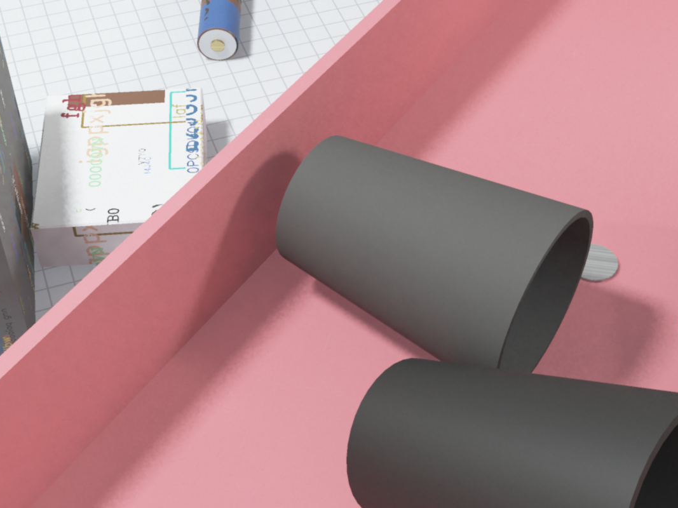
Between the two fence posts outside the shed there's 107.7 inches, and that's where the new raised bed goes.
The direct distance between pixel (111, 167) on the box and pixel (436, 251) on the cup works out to 6.7 inches.
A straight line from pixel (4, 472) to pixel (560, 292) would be 8.9 inches long.
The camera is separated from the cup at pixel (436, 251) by 17.9 inches.
